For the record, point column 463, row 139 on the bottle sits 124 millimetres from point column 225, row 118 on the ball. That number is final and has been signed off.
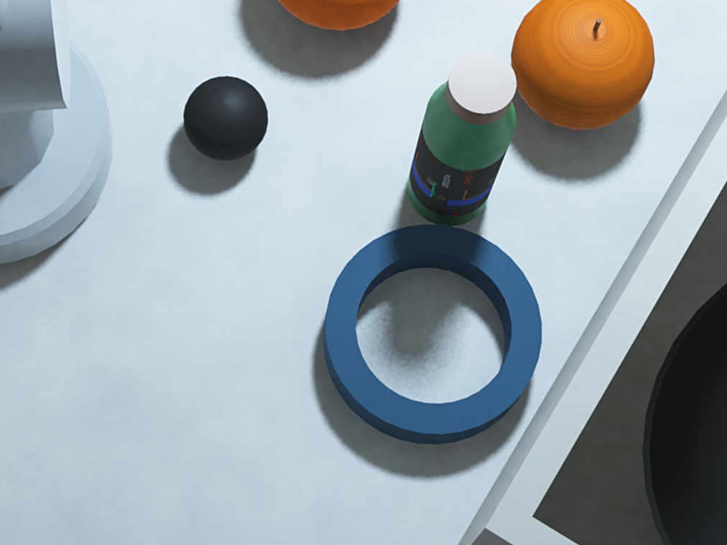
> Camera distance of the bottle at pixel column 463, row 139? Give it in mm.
747
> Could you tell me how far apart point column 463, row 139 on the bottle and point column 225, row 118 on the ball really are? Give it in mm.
124
